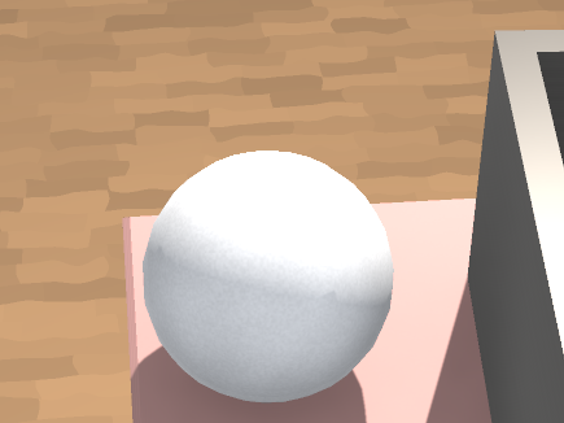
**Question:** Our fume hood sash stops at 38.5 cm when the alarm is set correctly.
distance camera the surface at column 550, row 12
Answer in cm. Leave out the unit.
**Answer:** 190.5

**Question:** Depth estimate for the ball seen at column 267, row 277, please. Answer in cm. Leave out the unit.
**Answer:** 39.3

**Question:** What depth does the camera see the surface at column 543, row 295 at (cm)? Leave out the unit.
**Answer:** 35.9

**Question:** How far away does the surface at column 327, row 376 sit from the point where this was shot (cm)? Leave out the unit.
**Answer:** 40.9

